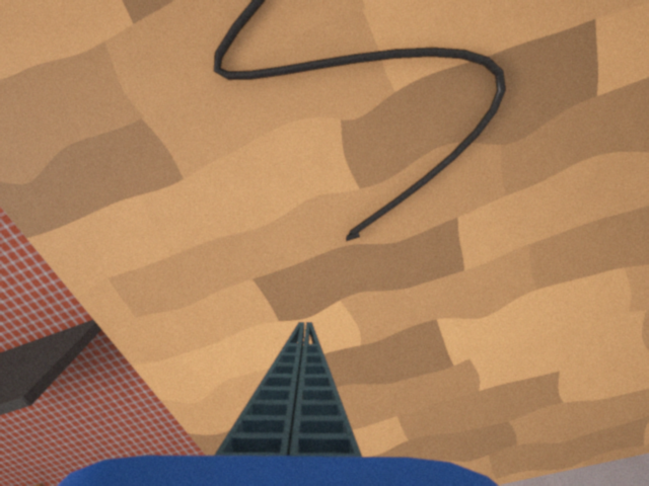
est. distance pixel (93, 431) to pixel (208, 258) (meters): 2.031
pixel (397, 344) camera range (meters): 0.294
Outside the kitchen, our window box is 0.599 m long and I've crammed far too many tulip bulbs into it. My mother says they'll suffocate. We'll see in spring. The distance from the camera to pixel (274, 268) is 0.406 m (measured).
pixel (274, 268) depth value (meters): 0.406
